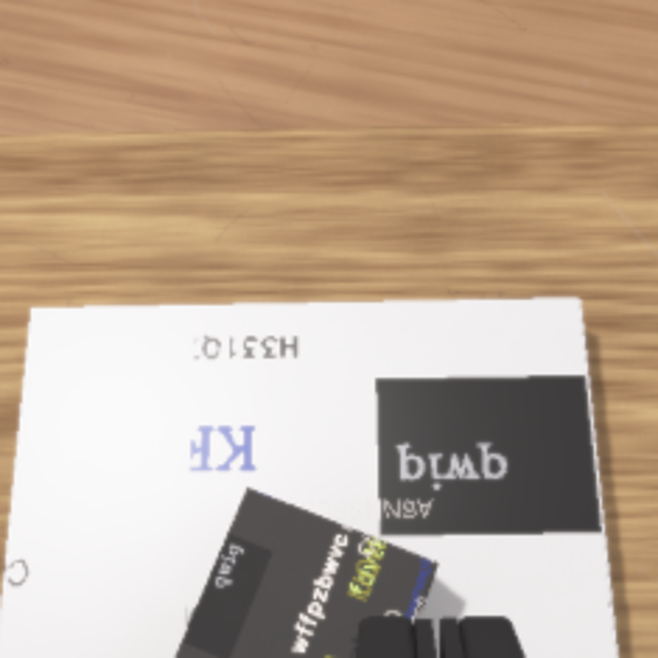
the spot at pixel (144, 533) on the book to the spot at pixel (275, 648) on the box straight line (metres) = 0.051
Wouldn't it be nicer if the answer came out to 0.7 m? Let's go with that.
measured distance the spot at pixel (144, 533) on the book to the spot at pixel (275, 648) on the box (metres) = 0.051
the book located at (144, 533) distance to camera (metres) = 0.284
